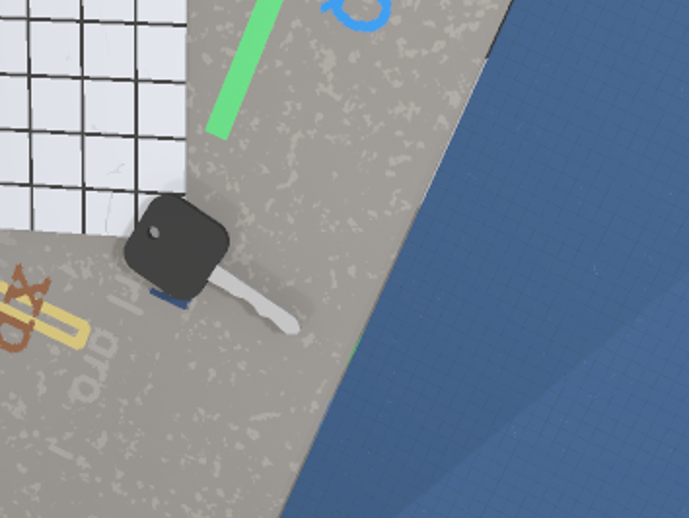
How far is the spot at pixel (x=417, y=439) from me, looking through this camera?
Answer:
110cm
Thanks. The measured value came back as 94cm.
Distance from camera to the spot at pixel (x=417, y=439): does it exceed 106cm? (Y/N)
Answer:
N
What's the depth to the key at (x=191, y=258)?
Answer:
27cm
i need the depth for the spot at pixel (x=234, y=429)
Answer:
28cm
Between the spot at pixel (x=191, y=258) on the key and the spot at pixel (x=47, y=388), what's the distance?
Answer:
6cm
